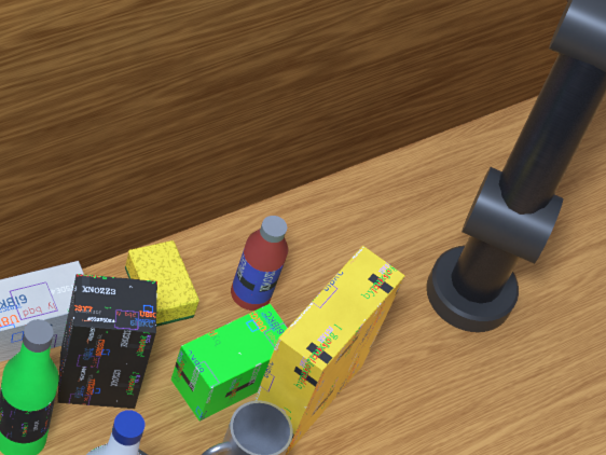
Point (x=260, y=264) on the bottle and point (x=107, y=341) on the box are 0.24 metres apart.
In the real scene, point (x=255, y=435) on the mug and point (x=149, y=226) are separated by 0.93 metres, point to point.
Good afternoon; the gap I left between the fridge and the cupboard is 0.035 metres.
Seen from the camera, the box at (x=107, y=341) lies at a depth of 1.9 metres.
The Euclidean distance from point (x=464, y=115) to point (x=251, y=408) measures 1.36 metres.
